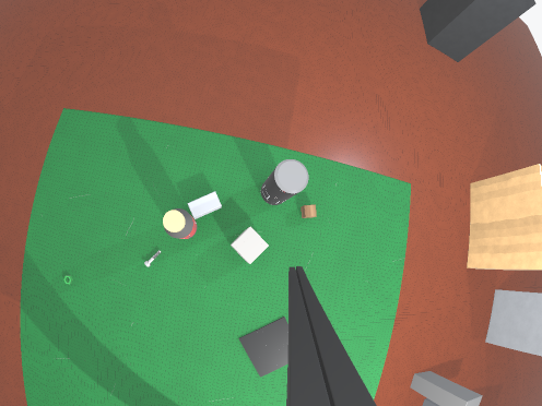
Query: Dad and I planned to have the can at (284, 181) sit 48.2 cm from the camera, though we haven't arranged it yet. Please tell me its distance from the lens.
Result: approximately 39.6 cm
